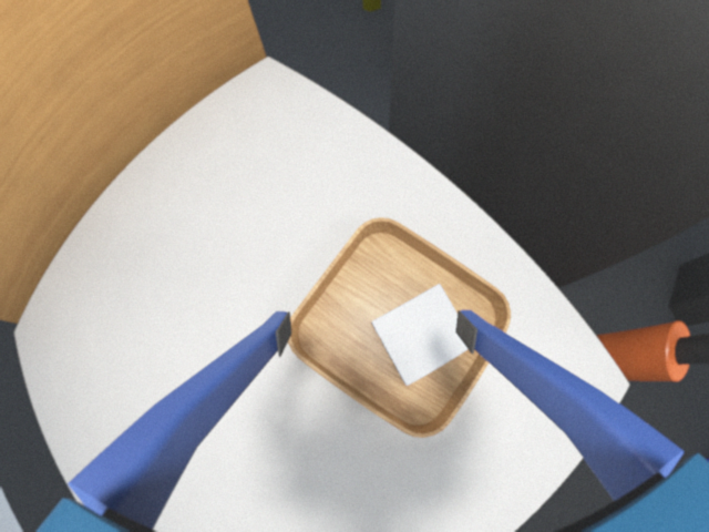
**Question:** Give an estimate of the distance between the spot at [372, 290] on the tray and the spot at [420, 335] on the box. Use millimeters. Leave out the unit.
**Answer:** 67

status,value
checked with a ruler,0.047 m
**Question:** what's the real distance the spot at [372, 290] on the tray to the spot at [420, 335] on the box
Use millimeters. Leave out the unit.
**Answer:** 47

